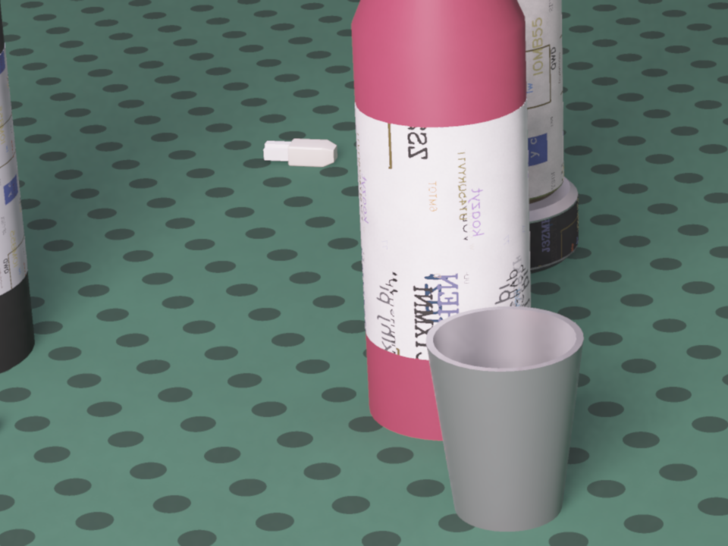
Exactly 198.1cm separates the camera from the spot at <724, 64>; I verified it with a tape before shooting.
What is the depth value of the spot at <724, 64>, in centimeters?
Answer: 198.1cm.
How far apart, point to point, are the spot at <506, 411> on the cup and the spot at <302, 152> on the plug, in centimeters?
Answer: About 57.2cm.
